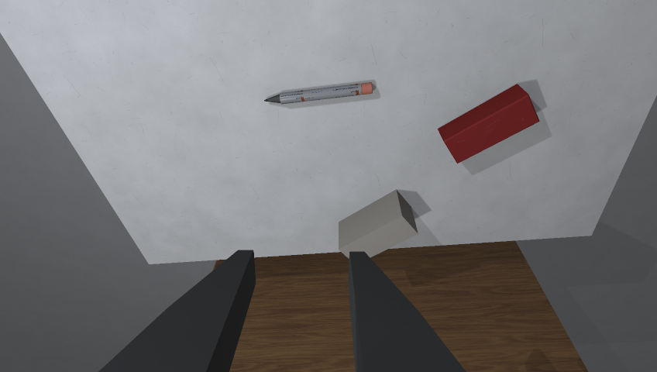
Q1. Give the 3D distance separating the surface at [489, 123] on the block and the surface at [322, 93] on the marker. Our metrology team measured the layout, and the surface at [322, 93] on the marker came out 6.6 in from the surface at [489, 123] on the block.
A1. 6.6 in.

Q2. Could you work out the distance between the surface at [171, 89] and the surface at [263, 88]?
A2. 3.8 in.

